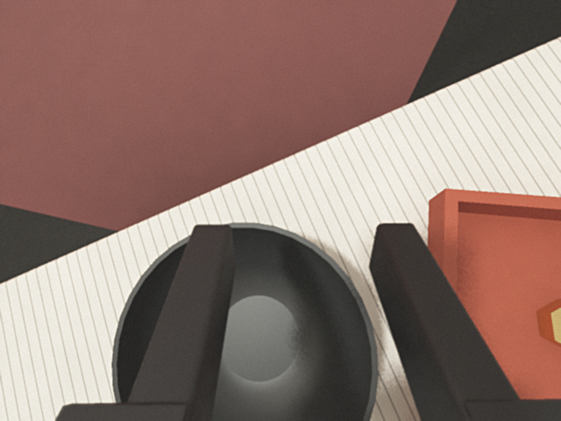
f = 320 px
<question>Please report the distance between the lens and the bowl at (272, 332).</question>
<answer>8.6in</answer>
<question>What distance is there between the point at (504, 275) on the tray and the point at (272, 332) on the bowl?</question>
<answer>6.1in</answer>
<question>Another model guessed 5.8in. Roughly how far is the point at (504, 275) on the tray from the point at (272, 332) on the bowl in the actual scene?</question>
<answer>6.1in</answer>
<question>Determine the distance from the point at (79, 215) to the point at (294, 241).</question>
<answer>36.8in</answer>
